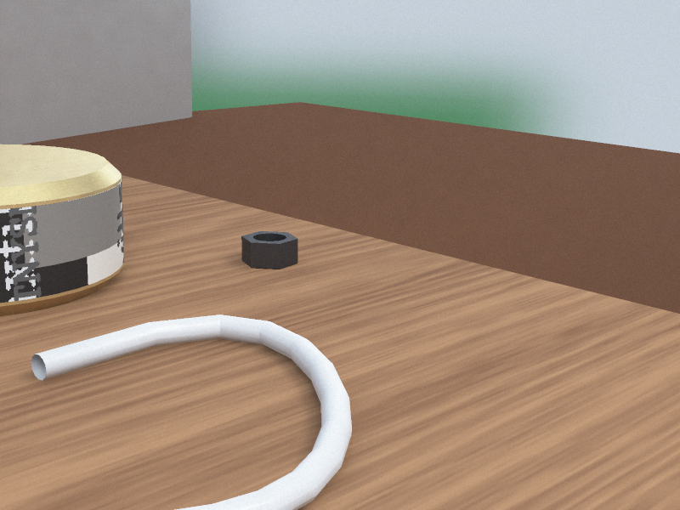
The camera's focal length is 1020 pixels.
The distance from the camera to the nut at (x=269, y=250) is 323 mm.
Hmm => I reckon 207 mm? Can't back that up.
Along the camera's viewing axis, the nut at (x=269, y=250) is 323 mm out.
